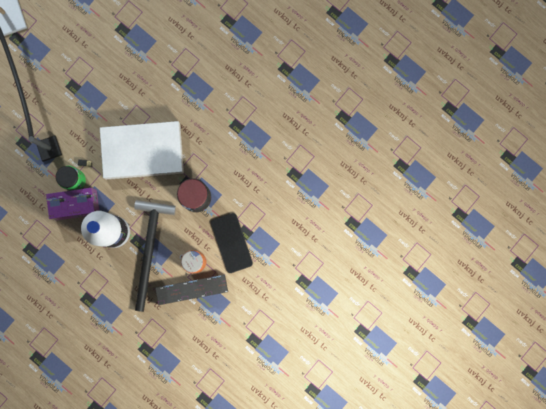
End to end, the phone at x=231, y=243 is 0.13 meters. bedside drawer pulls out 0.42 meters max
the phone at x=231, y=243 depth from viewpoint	2.24 meters
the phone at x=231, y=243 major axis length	0.13 meters
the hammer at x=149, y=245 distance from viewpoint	2.22 meters
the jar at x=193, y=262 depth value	2.14 meters
